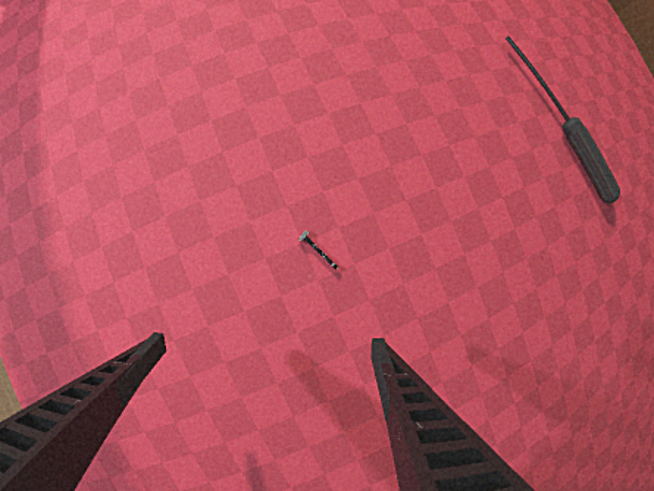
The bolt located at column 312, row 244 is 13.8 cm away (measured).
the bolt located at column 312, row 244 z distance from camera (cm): 13.8
